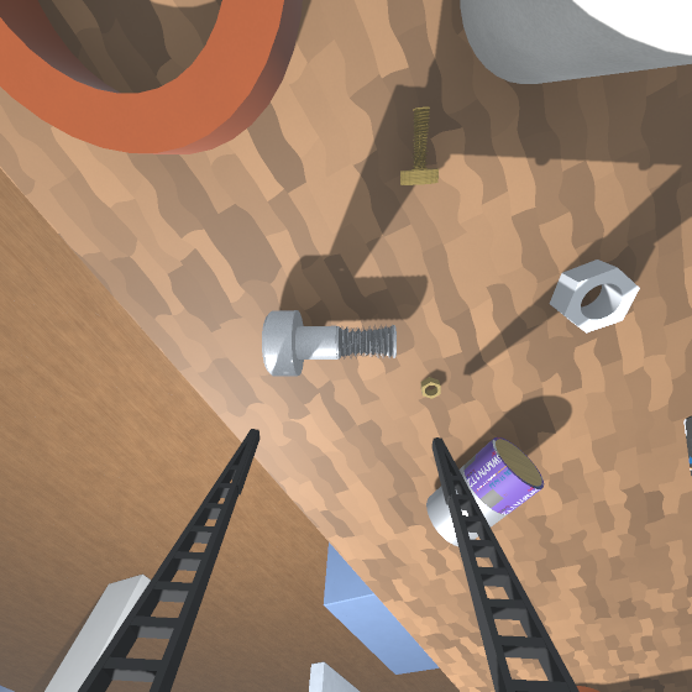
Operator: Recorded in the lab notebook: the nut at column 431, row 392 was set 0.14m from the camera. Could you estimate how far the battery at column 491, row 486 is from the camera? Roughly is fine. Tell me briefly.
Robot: Depth: 0.14m.
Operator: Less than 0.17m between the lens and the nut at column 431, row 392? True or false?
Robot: True.
